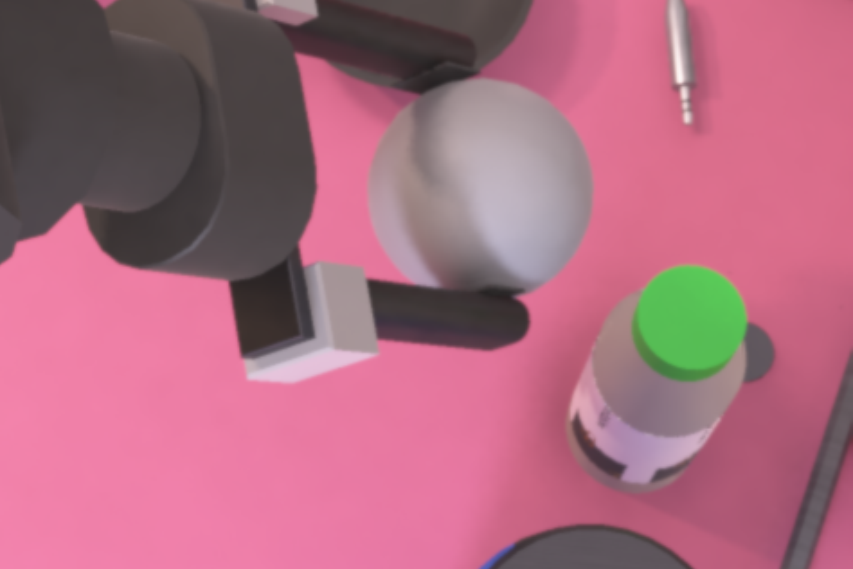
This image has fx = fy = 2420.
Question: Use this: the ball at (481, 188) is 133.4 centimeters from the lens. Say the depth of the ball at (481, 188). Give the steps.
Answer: Distance from the camera = 133.4 cm (as stated)
No estimate is needed, so the answer is 133.4 cm.
